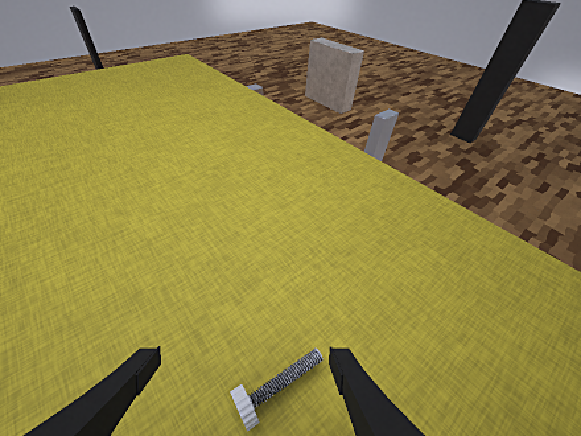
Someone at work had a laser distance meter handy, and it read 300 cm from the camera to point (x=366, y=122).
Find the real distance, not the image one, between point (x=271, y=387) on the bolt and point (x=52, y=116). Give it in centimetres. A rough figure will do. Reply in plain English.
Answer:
I get 54 cm.
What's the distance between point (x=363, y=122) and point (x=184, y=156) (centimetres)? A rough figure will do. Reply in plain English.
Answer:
Straight line: 295 cm.
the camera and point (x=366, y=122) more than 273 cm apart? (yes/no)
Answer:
yes
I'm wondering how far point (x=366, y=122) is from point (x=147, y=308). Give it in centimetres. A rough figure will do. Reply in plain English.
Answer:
I get 315 cm.
